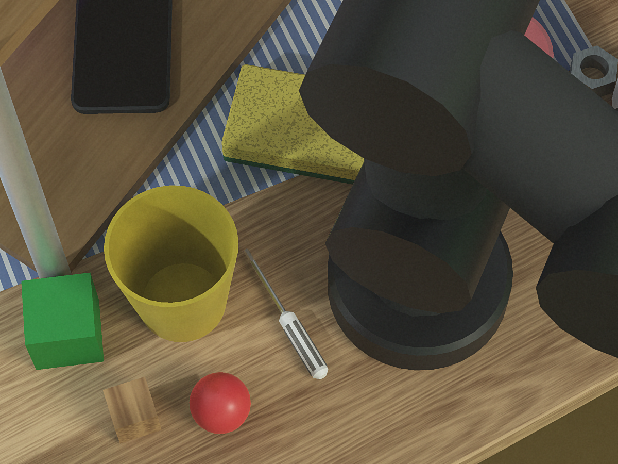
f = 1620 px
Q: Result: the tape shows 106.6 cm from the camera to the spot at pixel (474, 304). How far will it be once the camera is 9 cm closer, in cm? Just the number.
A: 97.6
